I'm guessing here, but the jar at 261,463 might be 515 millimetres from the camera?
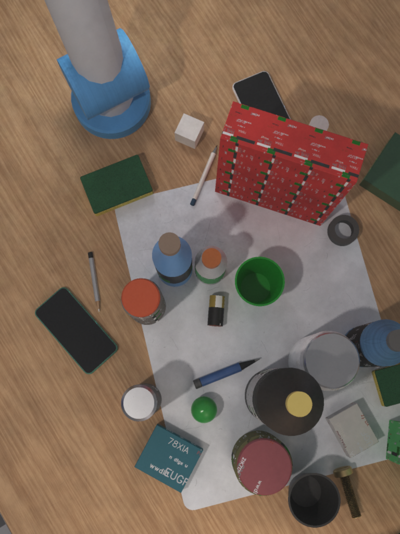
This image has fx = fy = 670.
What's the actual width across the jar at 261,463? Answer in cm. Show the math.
Depth ≈ 99.4 cm
Opposite edges: (235, 475), (288, 449)
Size in the image = √((288 − 235)² + (475 − 449)²) = 59 px
Actual size = depth × size in the image ÷ focal length = 99.4 × 59 ÷ 670 = 8.8 cm
